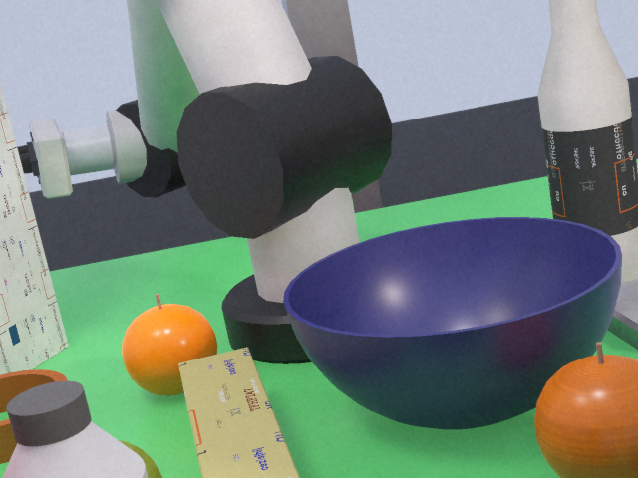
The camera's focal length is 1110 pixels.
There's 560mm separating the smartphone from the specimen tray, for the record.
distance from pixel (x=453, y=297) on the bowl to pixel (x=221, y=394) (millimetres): 175
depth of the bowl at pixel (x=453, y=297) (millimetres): 716
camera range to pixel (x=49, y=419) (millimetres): 415
